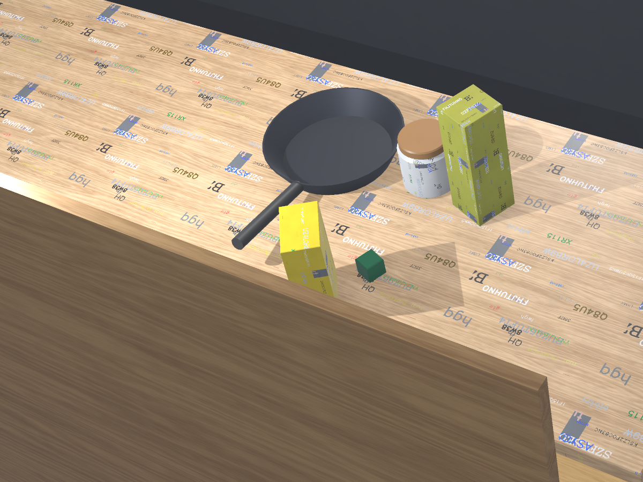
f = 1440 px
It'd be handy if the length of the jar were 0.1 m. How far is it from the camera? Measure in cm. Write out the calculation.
True size ≈ 12.4 cm
Endpoints: (415, 120), (428, 197)
Size in pixels = √((428 − 415)² + (197 − 120)²) = 78 px
Depth = focal length × true size / size in pixels = 1440 × 12.4 / 78 = 228.9 cm
